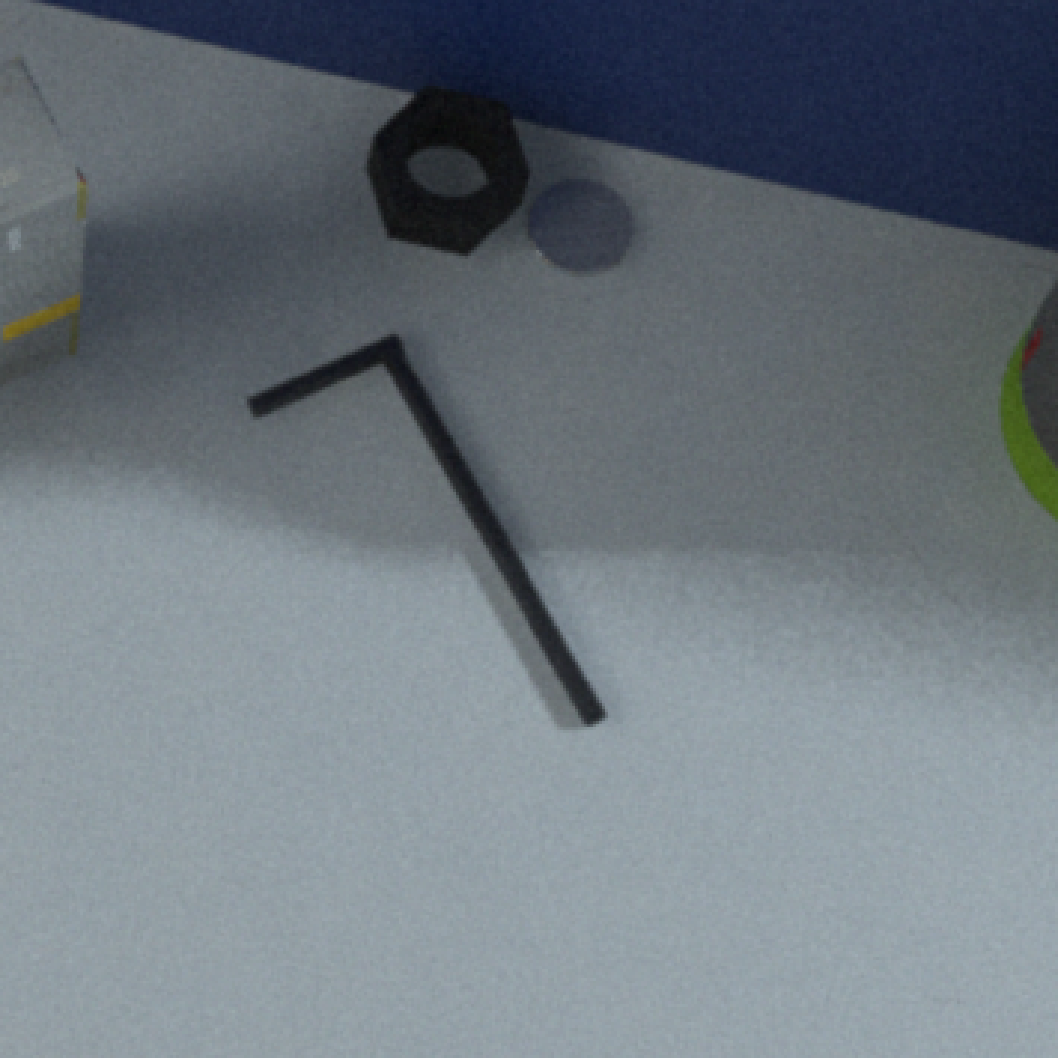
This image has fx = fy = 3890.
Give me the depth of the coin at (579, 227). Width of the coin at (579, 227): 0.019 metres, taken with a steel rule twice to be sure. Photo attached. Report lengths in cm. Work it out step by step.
True size = 1.9 cm (your figure)
Edges: (529, 227), (633, 227)
Apparent size = 633 - 529 = 104 px
Depth = focal length * true size / apparent size = 3890 * 1.9 / 104 = 71.1 cm
